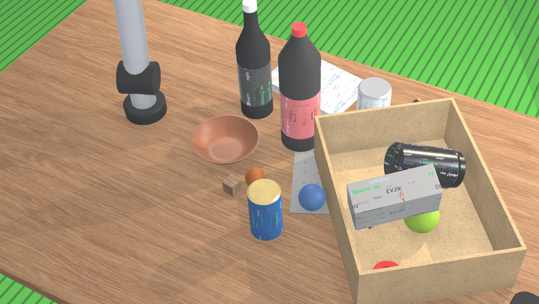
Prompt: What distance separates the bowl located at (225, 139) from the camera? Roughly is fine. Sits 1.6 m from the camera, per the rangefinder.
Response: The camera is 1.6 m from the bowl located at (225, 139).

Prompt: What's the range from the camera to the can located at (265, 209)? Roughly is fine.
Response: Depth: 1.3 m.

